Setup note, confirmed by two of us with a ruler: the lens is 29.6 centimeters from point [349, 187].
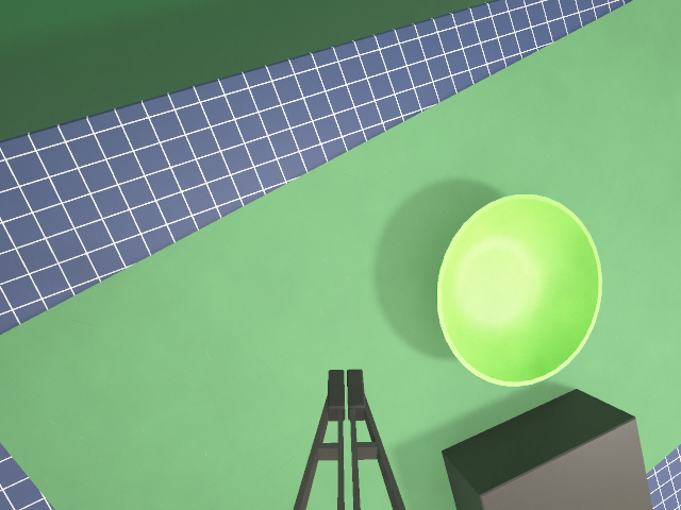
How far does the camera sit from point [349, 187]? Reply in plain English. Point [349, 187] is at a depth of 29.6 centimeters.
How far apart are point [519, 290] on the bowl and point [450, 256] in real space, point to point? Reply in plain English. Measured point to point, point [519, 290] on the bowl and point [450, 256] are 9.4 centimeters apart.
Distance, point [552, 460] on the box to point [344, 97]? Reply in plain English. The direct distance between point [552, 460] on the box and point [344, 97] works out to 35.2 centimeters.
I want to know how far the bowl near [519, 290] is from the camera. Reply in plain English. The distance from the camera to the bowl near [519, 290] is 33.5 centimeters.
